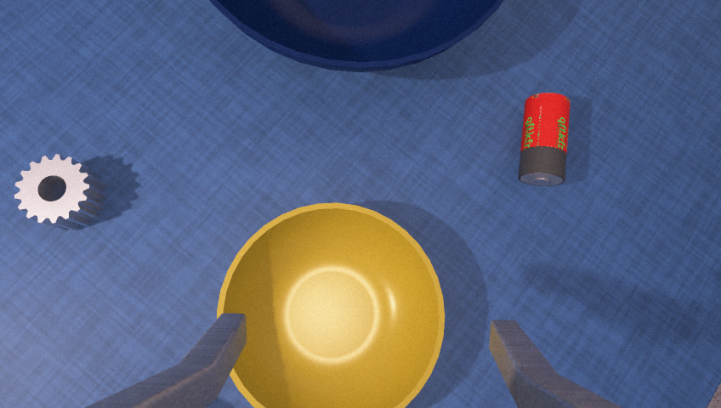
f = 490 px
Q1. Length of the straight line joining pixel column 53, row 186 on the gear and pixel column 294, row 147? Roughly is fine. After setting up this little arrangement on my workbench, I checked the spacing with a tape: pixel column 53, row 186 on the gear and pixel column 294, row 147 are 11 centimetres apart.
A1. According to the information above, 11 centimetres.

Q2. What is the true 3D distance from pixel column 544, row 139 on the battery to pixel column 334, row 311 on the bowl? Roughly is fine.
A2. Straight line: 13 centimetres.

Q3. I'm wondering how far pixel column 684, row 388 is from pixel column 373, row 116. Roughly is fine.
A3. I get 20 centimetres.

